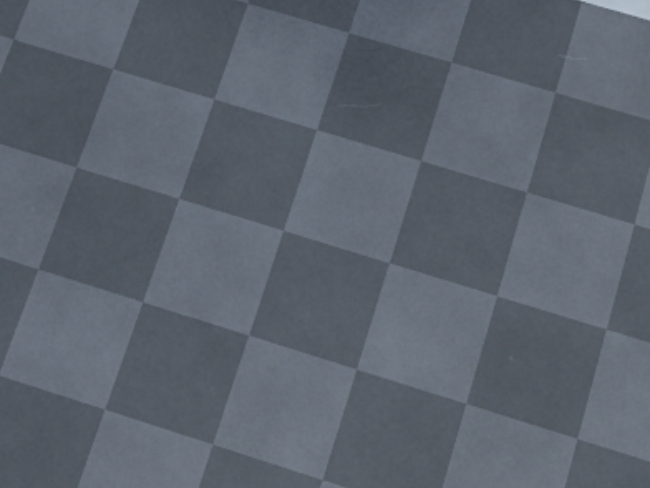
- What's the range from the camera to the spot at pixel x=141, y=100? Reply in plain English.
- The spot at pixel x=141, y=100 has a depth from the camera of 0.408 m.
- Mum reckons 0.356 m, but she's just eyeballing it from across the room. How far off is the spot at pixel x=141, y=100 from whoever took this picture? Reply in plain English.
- In camera coordinates, the spot at pixel x=141, y=100 has a depth of 0.408 m.
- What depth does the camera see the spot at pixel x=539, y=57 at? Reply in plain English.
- The depth at the spot at pixel x=539, y=57 is 0.412 m.
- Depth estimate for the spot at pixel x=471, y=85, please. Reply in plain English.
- The z-distance from the camera to the spot at pixel x=471, y=85 is 0.409 m.
